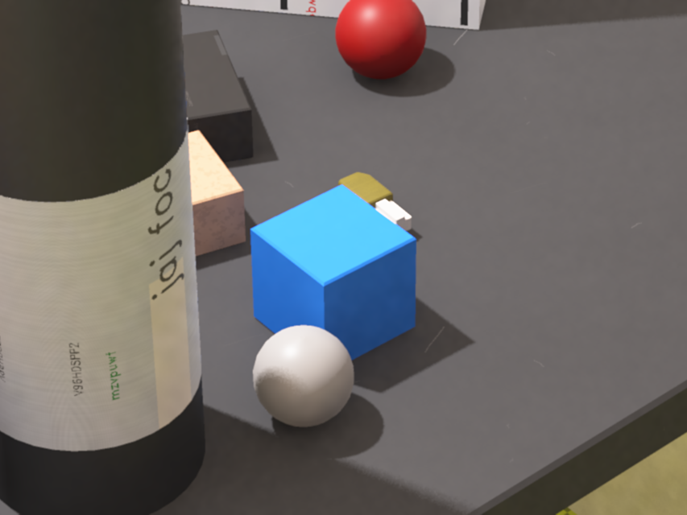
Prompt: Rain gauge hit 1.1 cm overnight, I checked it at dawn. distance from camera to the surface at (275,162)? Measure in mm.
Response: That's 1135 mm.

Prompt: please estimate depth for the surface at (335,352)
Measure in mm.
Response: Somewhere near 977 mm.

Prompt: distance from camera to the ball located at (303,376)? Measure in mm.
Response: It's 969 mm away.

